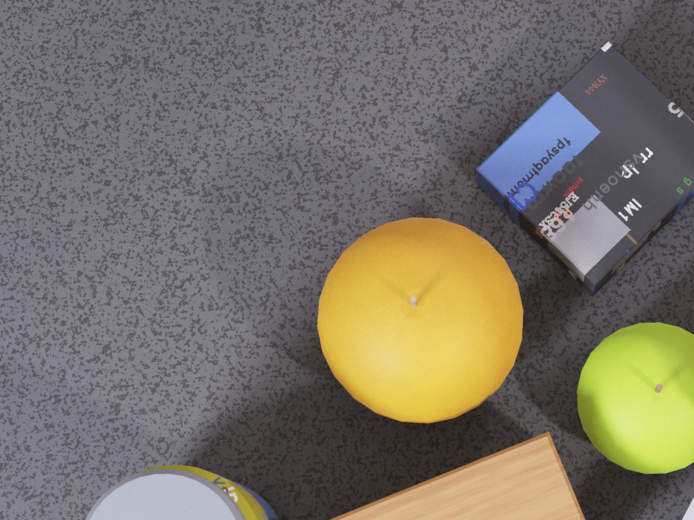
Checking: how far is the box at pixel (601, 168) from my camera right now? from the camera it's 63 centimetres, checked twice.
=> 63 centimetres
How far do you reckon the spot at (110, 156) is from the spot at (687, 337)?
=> 23.3 centimetres
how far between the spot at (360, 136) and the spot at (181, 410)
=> 12.5 centimetres
